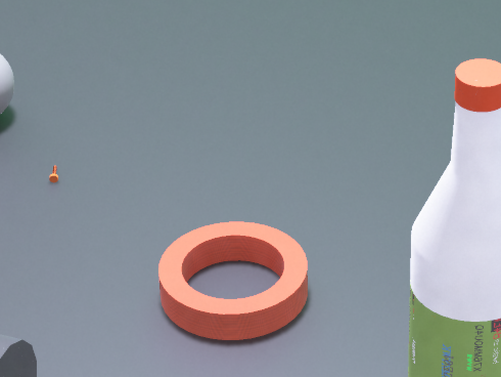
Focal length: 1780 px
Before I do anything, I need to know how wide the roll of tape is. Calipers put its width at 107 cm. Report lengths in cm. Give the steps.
107 cm can't be right, so I'll go by the picture.
Distance from the camera ≈ 130.0 cm
Endpoints: (160, 281), (307, 281)
Apparent span = 307 - 160 = 147 px
True span = distance from the camera · apparent span / focal length = 130.0 · 147 / 1780 = 10.7 cm
